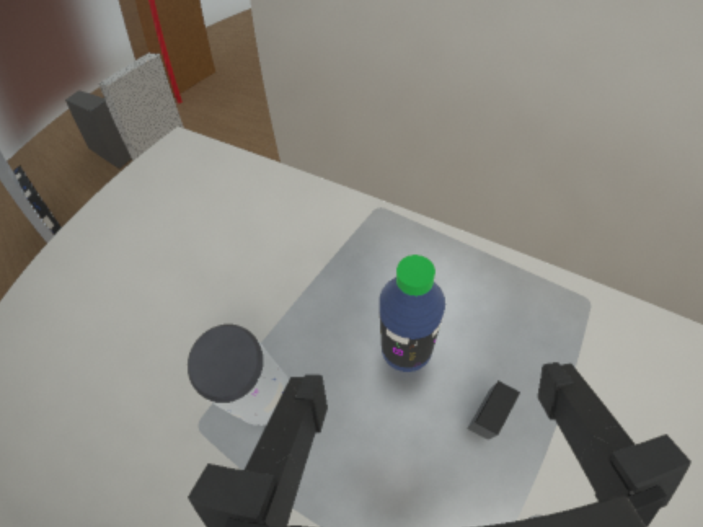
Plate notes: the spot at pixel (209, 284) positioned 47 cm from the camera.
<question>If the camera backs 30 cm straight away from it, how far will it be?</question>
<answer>77 cm</answer>
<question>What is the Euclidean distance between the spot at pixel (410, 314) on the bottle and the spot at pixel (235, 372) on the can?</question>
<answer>15.4 cm</answer>
